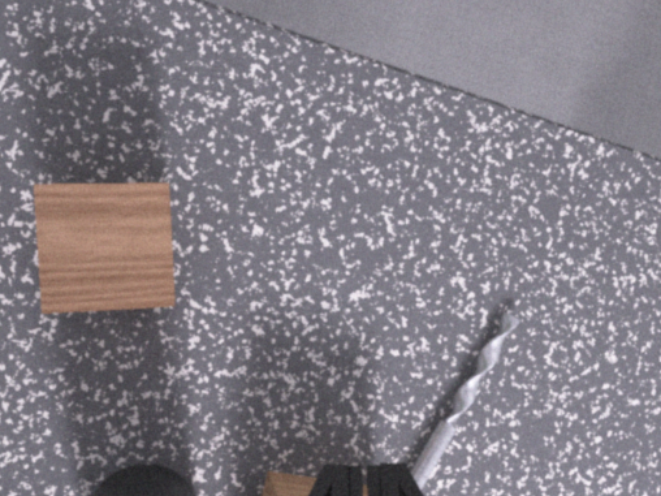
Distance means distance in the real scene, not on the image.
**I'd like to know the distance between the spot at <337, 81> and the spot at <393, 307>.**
~8.2 centimetres.

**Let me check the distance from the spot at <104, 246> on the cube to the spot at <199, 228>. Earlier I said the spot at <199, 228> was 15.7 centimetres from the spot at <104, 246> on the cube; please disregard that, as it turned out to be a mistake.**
~4.4 centimetres.

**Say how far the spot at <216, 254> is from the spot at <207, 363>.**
~3.7 centimetres.

